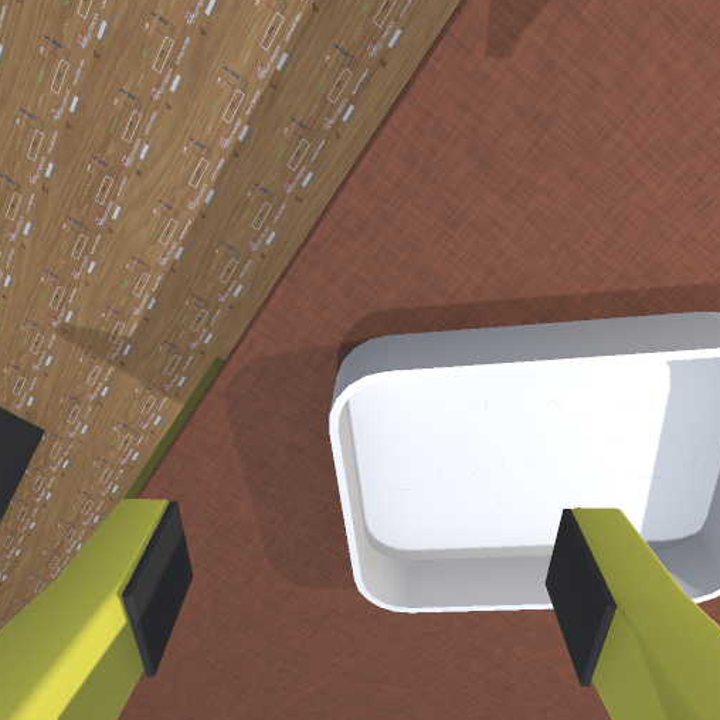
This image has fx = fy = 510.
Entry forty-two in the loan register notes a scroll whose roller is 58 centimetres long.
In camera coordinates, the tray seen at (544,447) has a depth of 30 centimetres.
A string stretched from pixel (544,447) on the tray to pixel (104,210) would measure 114 centimetres.
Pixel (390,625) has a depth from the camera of 39 centimetres.
